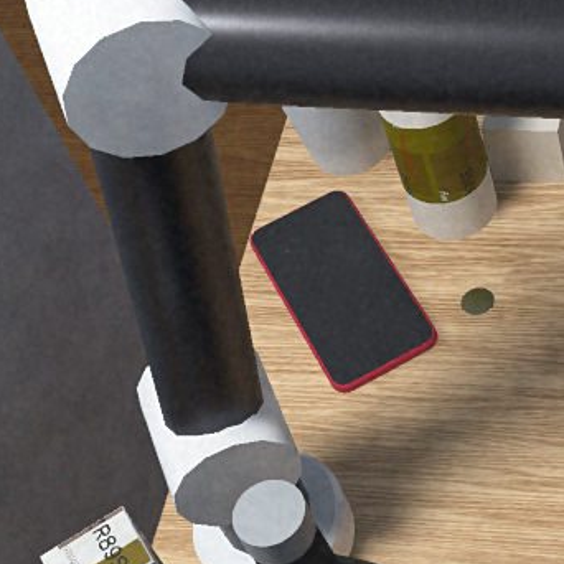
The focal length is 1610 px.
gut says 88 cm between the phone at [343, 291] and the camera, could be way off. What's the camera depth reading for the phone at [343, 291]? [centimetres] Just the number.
108.1
